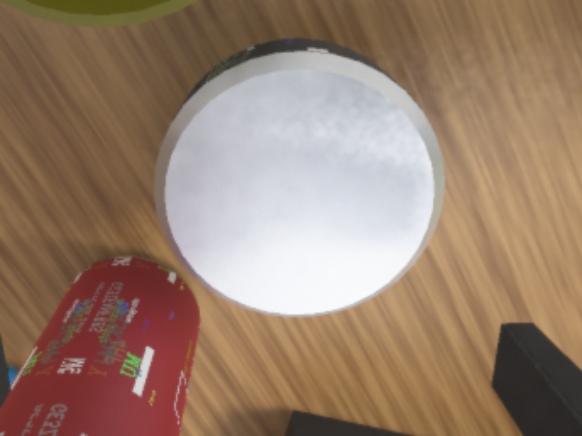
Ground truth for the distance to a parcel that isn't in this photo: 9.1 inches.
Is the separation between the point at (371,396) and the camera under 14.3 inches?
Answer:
yes
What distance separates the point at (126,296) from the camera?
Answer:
7 inches
